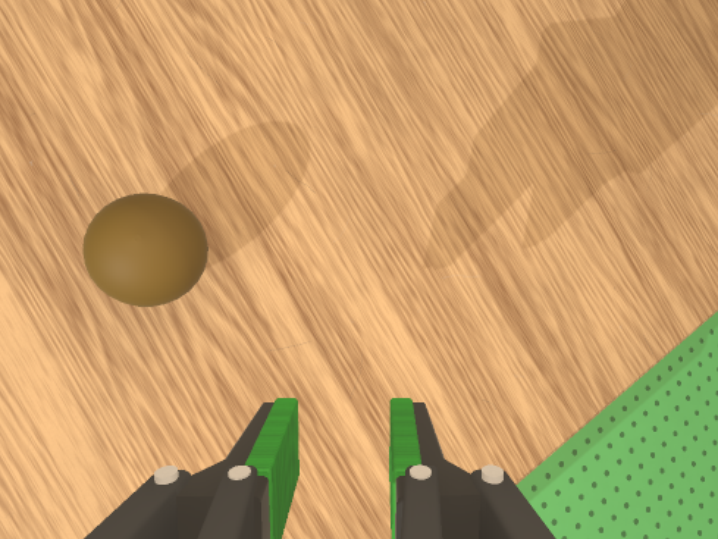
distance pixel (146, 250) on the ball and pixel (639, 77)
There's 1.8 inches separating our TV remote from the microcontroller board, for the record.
11 inches
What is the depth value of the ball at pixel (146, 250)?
7 inches
